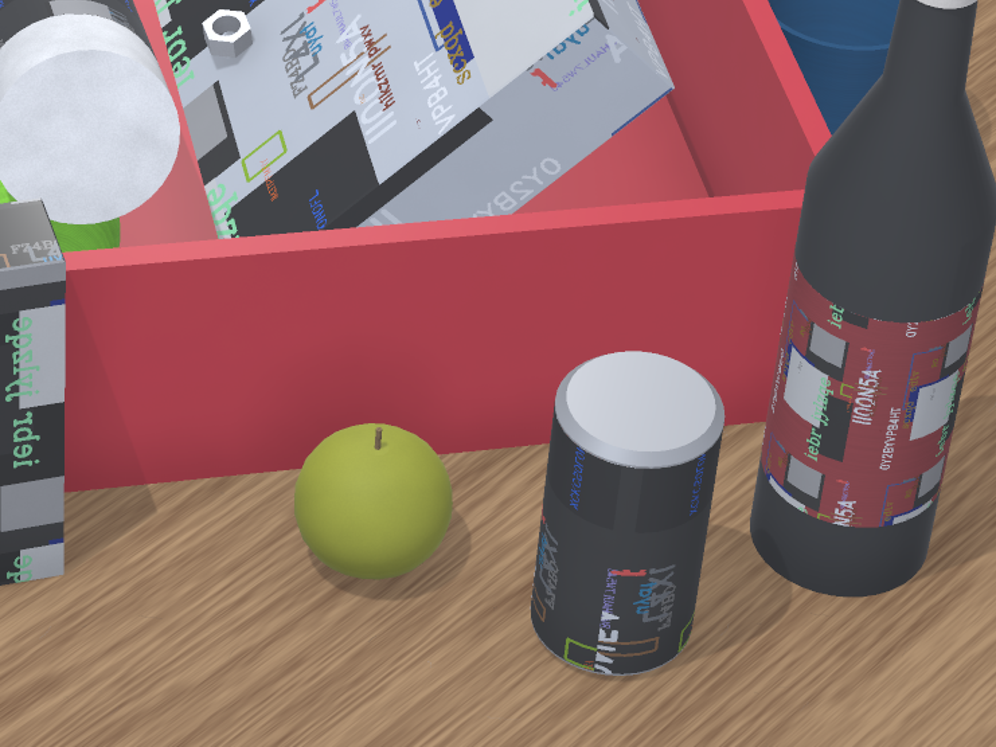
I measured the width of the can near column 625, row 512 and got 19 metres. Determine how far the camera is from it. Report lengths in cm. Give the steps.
19 metres can't be right, so I'll go by the picture.
Physical size ≈ 6.5 cm
Edge pixels: (543, 500), (708, 526)
Size in pixels = √((708 − 543)² + (526 − 500)²) = 167 px
Focal length ≈ 3780 px
Depth = focal length × physical size / size in pixels = 3780 × 6.5 / 167 = 147.1 cm
